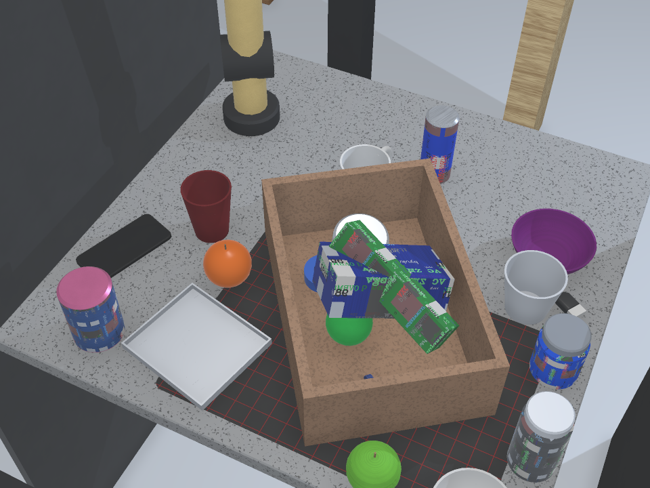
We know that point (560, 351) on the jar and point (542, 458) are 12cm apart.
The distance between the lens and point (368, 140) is 121cm.
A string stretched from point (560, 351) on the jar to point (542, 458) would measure 12cm.
